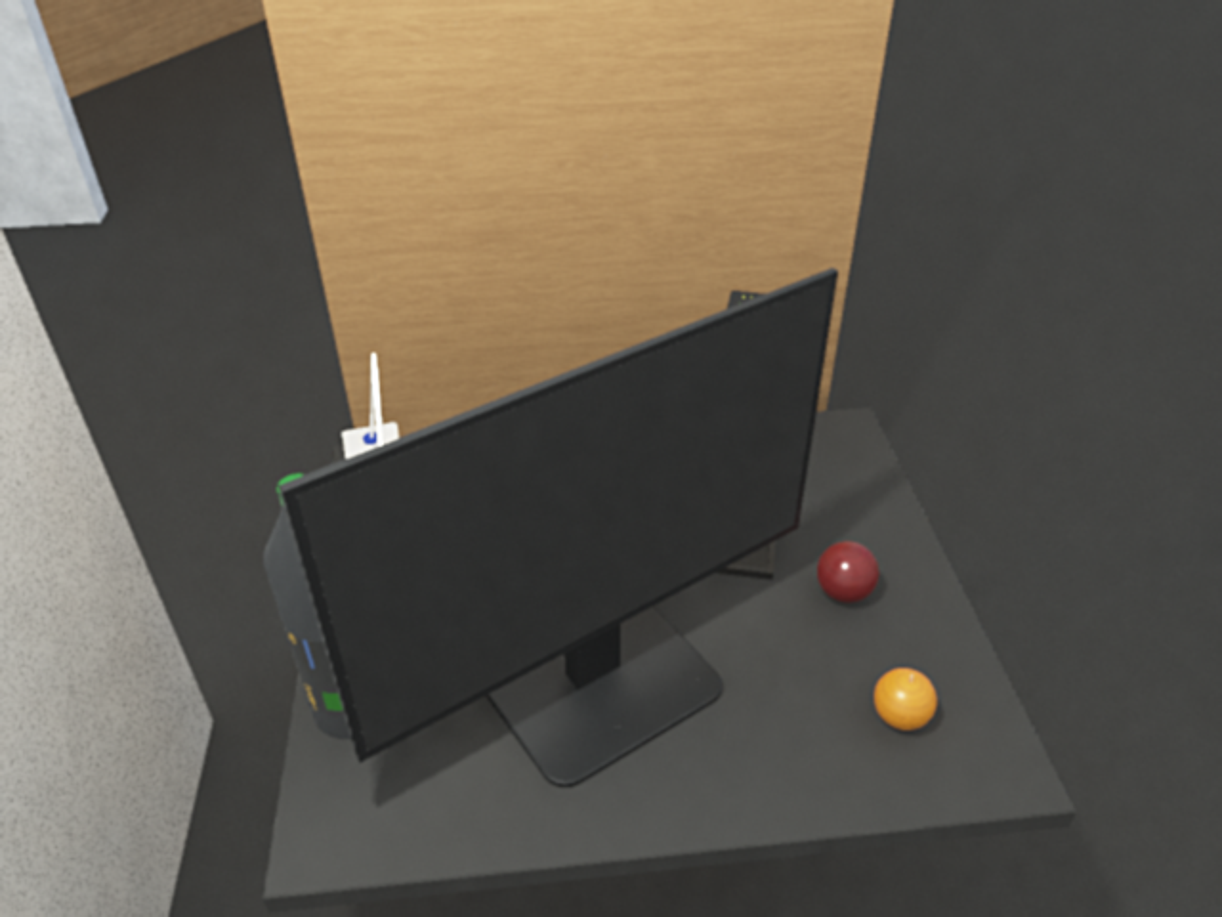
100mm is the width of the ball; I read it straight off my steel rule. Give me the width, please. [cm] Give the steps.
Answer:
True span ≈ 10.0 cm (from the question)
There's nothing to calculate: the width is 10.0 cm.
